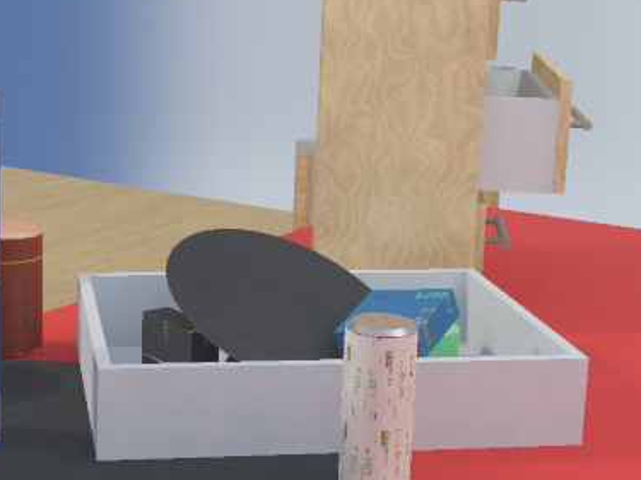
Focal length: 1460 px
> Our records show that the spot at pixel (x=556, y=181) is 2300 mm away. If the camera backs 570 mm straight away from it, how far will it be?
2870 mm.
